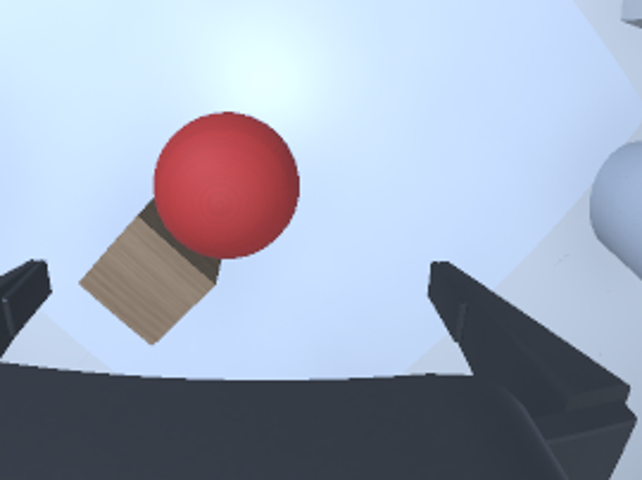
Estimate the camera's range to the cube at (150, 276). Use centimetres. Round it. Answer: 19 centimetres
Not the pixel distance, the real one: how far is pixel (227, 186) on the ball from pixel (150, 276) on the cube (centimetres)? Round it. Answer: 5 centimetres
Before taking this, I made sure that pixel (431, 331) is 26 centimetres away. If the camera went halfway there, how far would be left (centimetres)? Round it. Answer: 13 centimetres
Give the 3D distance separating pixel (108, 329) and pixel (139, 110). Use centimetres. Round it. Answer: 11 centimetres
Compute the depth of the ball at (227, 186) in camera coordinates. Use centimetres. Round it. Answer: 17 centimetres
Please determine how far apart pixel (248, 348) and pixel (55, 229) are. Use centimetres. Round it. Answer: 11 centimetres
